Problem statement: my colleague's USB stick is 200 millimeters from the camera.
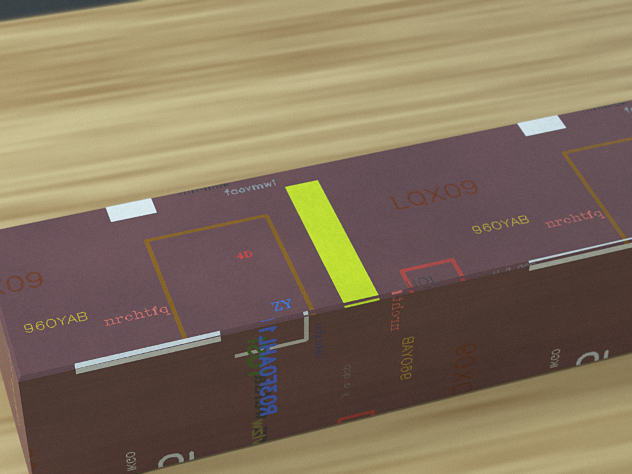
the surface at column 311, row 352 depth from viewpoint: 373 millimeters
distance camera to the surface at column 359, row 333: 374 millimeters
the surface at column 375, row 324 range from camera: 374 millimeters
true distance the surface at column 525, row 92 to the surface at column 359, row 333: 140 millimeters
